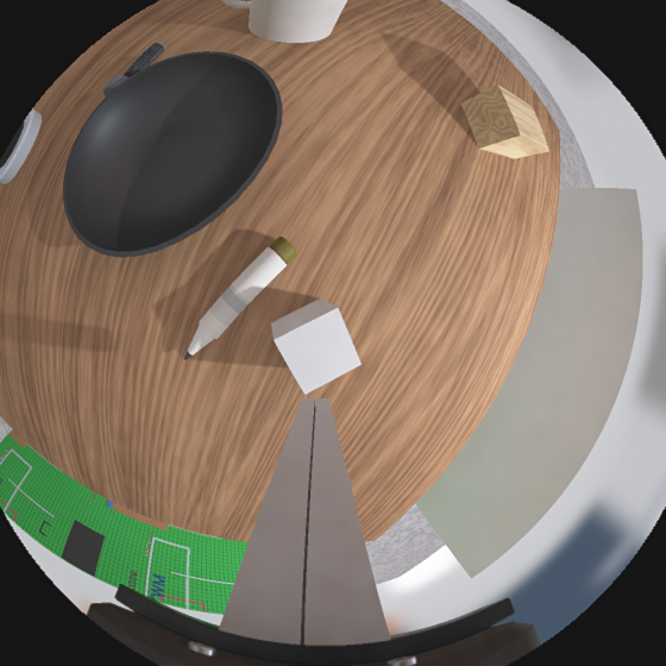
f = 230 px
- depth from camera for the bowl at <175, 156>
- 4 in.
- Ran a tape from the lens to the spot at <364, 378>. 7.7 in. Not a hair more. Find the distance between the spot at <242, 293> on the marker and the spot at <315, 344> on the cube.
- 2.1 in.
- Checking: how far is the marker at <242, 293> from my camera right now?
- 5.2 in.
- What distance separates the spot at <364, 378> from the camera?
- 7.7 in.
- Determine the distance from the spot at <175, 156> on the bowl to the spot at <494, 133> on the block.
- 11.5 in.
